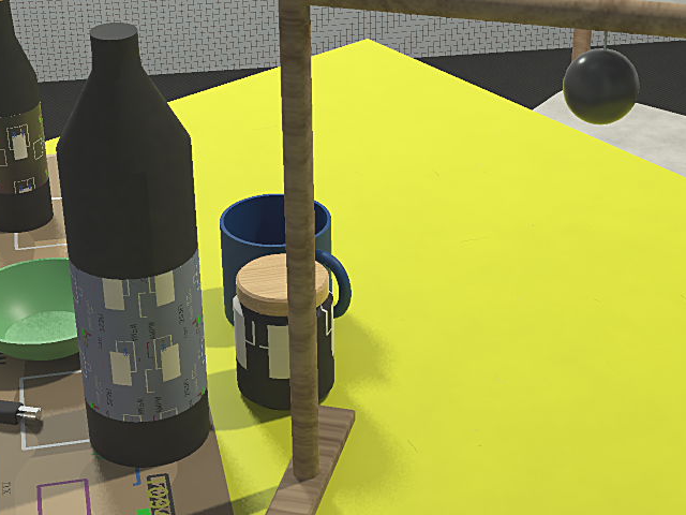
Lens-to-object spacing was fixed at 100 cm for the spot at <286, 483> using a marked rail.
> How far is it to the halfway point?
50 cm
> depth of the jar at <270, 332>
~105.2 cm
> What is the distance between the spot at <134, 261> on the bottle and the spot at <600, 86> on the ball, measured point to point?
~32.7 cm
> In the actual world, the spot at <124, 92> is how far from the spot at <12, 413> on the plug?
~28.3 cm
